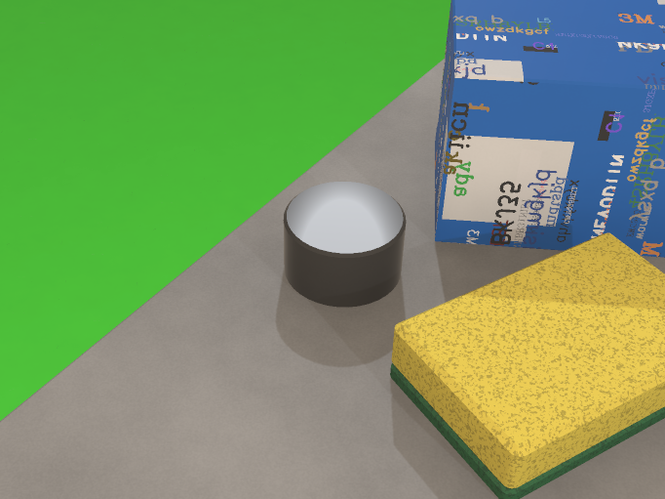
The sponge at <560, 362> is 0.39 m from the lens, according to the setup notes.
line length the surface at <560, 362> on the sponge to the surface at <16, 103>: 2.861 m
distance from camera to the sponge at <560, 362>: 0.39 m
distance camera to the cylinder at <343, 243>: 0.443 m
